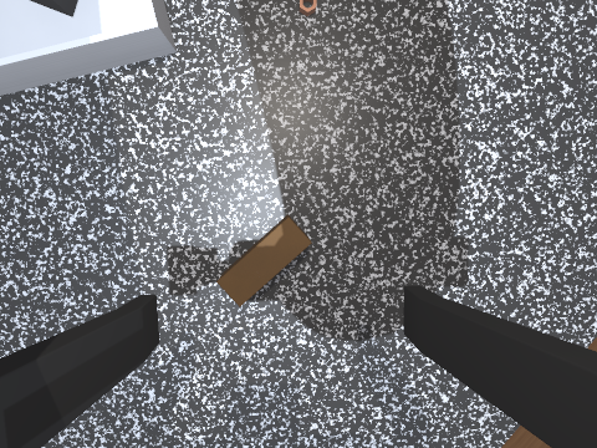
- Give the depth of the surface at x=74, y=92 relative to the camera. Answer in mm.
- 268 mm
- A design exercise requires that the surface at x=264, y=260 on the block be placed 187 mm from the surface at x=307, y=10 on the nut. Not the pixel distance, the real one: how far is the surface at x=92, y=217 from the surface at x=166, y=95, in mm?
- 118 mm
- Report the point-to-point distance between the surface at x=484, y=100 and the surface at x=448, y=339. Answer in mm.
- 237 mm
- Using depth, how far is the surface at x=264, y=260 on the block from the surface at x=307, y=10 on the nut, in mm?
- 196 mm
